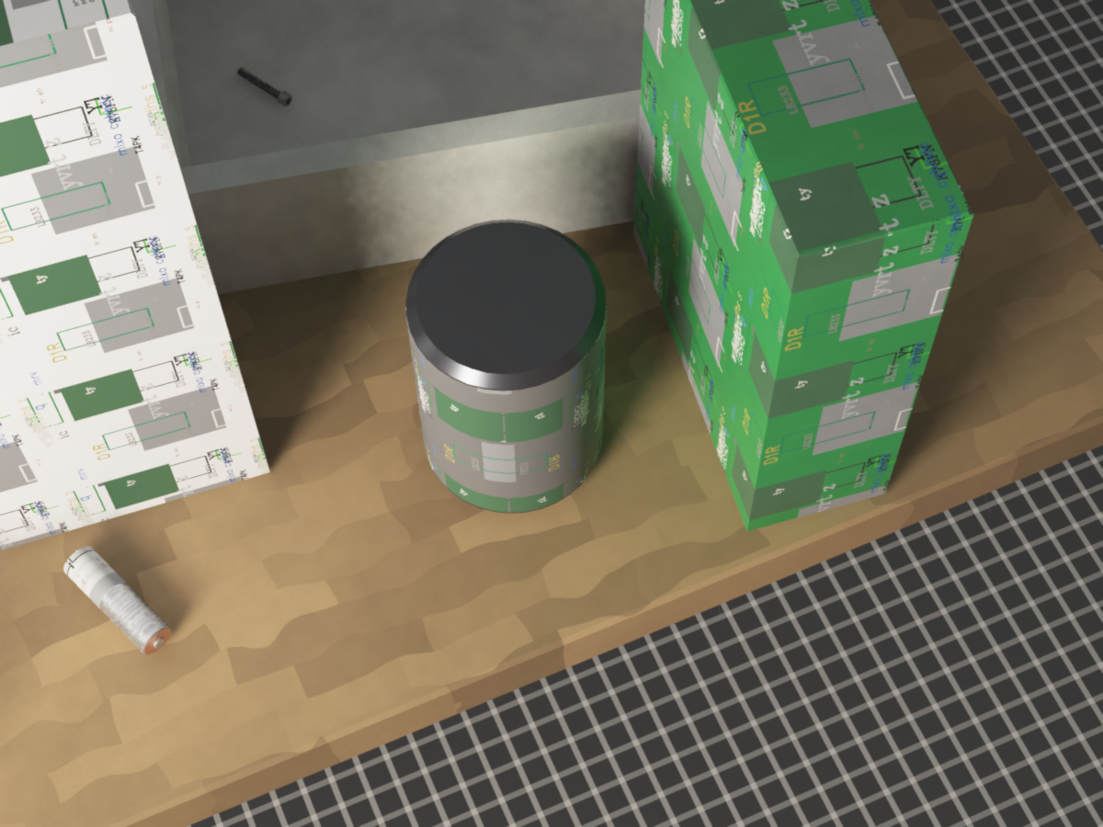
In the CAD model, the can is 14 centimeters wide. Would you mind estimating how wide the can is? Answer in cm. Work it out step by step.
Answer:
Actual span: about 14.0 cm (given)
Answer: 14.0 cm
